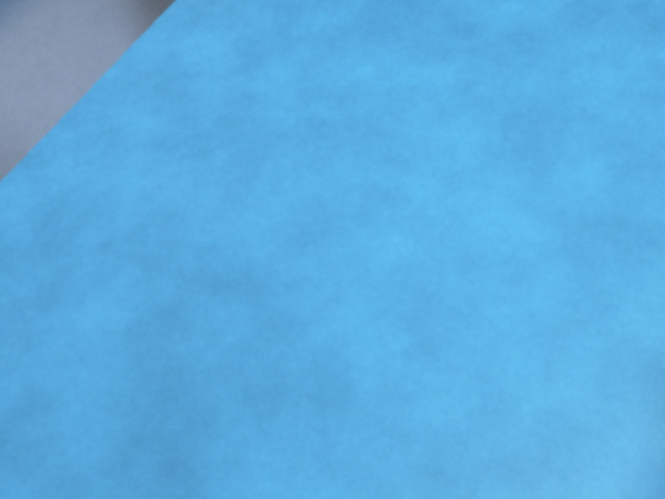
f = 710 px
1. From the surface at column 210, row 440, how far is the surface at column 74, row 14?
50.6 centimetres
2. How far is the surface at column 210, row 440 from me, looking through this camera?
35.3 centimetres
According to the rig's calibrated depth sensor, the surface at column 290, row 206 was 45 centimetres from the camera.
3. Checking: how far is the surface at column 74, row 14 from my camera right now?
69.7 centimetres
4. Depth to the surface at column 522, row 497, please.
30.6 centimetres
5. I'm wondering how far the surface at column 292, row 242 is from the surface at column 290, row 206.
3.1 centimetres
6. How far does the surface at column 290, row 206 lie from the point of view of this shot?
45 centimetres
